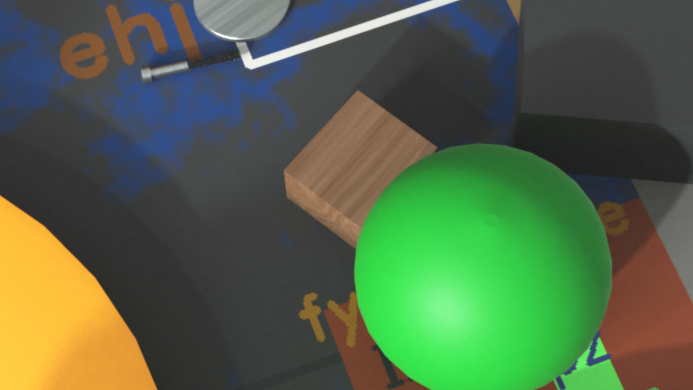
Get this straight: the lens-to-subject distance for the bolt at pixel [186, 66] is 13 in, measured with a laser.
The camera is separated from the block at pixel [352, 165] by 12.2 in.
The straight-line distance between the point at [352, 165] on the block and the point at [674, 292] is 2.7 in.
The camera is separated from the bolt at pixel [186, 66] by 13 in.
